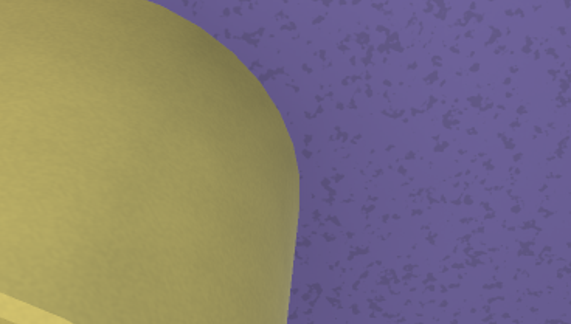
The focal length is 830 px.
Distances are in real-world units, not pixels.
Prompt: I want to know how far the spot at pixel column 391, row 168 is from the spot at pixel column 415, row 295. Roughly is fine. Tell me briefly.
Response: About 0.03 m.

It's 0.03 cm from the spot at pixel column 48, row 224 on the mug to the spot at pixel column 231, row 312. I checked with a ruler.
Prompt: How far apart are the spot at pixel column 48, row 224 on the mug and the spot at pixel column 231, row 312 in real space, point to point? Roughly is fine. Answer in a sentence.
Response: I think there's been a mix-up: it looks like 0.03 m, not 0.03 cm.

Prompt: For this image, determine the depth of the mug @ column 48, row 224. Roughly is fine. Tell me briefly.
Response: I'd say 0.1 m.

